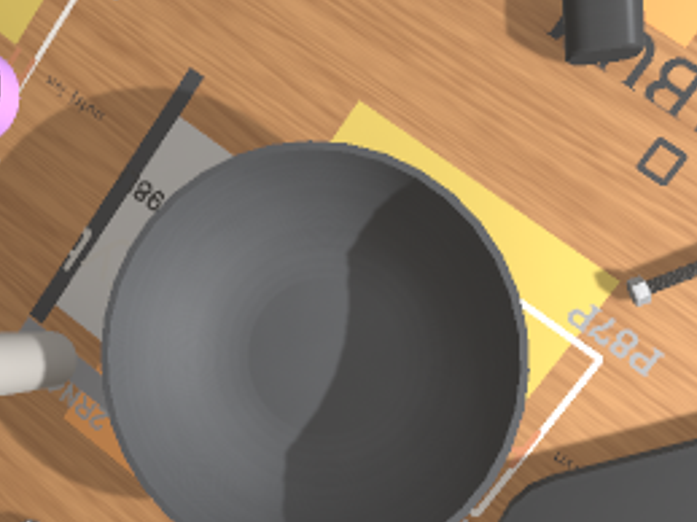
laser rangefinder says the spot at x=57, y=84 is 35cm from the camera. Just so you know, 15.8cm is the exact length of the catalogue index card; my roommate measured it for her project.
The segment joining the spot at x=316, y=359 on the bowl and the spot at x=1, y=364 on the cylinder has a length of 11.8cm.
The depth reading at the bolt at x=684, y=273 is 29.9cm.
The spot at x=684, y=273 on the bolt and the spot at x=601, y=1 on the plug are 10cm apart.
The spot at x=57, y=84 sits 35cm from the camera.
